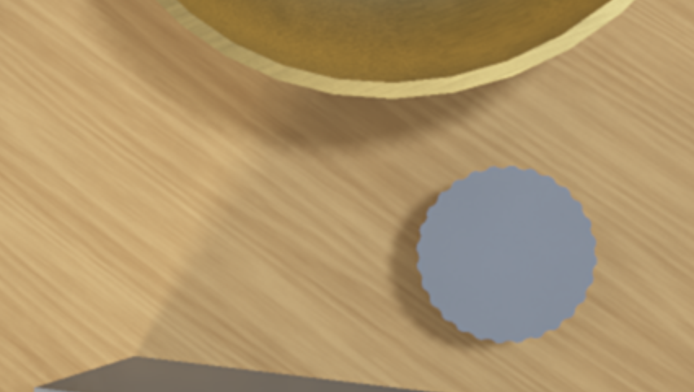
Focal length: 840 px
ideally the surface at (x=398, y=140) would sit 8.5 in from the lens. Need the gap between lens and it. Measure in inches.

Somewhere near 7.7 in.

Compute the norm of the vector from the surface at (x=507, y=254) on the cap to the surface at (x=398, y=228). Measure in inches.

roughly 1.1 in

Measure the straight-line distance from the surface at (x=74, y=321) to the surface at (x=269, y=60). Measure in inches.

3.3 in

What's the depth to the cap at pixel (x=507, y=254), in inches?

I'd say 7 in.

